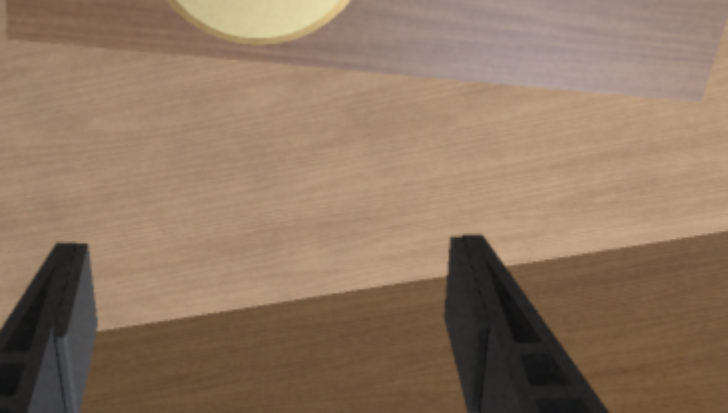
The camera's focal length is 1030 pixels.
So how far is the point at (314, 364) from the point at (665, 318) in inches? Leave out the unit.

18.6

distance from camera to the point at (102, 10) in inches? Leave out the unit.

17.3

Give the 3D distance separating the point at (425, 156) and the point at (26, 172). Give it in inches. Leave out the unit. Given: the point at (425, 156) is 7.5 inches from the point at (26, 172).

7.5

